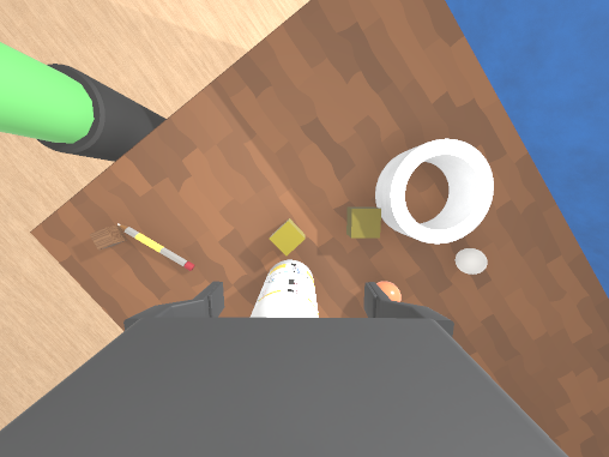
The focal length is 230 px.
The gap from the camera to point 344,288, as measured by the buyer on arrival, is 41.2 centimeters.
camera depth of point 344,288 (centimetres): 41.2
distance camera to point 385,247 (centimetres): 40.1
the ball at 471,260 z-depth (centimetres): 36.6
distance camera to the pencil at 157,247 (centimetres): 38.4
